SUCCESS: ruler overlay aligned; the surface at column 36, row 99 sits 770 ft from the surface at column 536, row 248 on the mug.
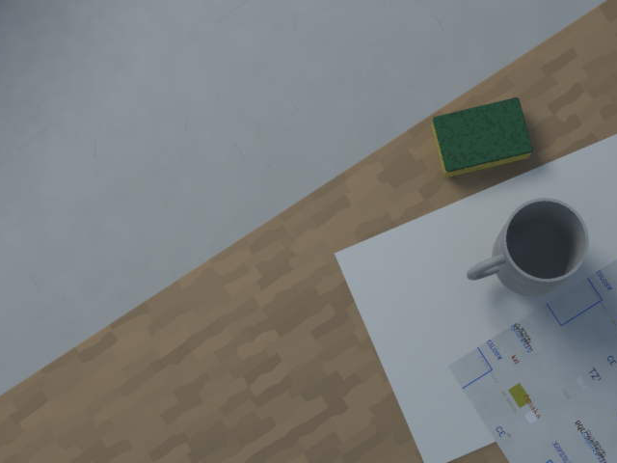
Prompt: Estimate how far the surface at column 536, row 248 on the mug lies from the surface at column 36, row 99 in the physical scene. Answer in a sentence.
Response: I think there's been a mix-up: it looks like 3.5 ft, not 770 ft.

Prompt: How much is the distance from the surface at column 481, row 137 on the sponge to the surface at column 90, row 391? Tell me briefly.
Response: roughly 1.6 ft

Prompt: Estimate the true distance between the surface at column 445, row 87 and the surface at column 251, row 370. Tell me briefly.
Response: Close to 2.9 ft.

